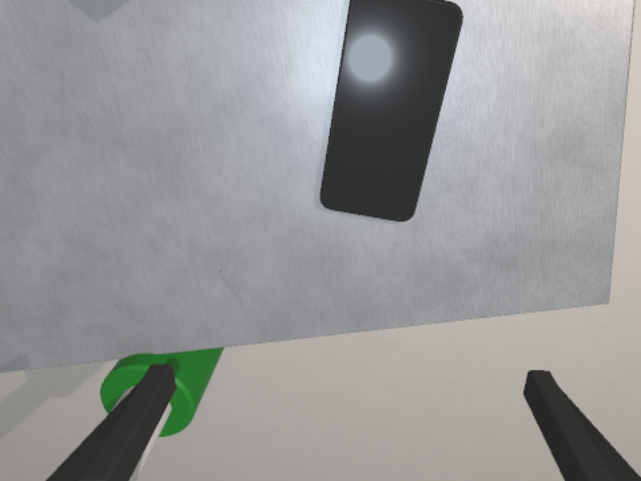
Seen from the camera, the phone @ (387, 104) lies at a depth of 31.5 centimetres.
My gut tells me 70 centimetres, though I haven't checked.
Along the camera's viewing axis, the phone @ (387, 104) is 31.5 centimetres out.
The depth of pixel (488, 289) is 37.7 centimetres.
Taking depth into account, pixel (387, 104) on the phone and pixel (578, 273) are 21.3 centimetres apart.
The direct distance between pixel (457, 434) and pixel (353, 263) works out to 115.8 centimetres.
